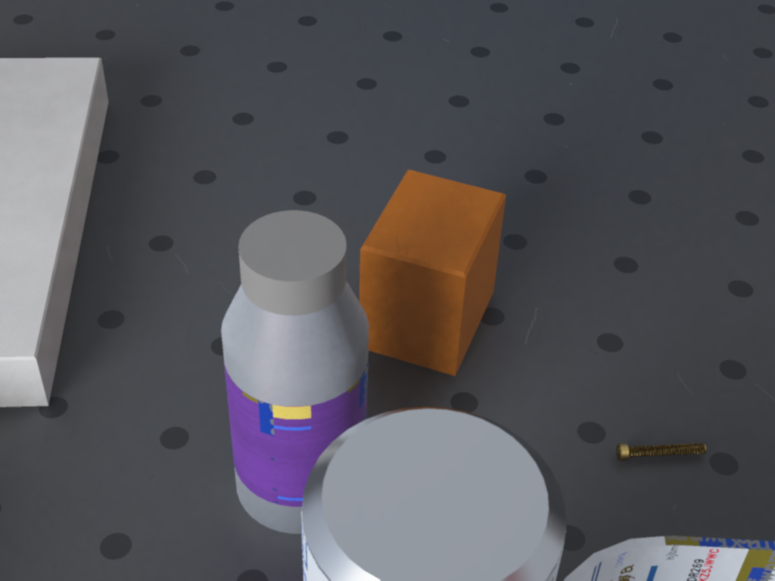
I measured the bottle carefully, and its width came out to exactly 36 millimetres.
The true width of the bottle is 36 millimetres.
